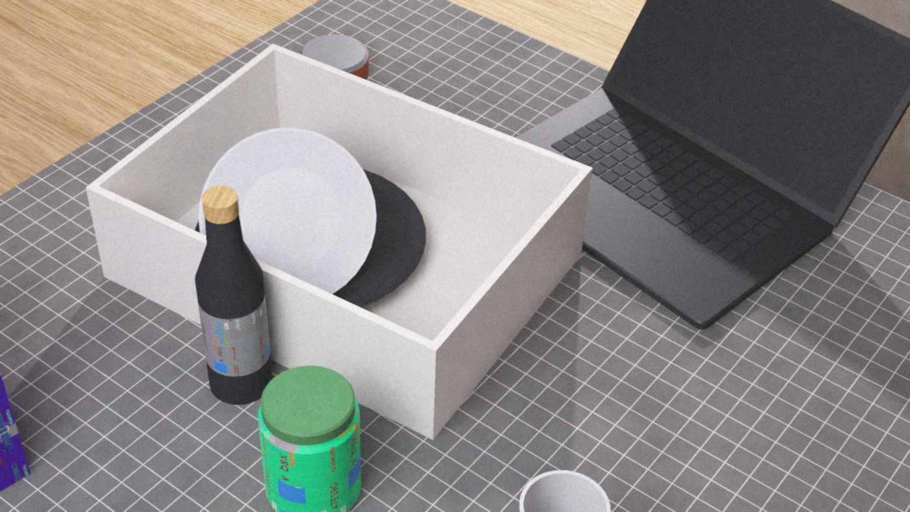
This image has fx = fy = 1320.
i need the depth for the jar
107.1 centimeters
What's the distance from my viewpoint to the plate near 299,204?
133.4 centimeters
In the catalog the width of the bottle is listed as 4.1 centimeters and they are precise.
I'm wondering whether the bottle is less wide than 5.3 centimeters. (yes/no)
yes
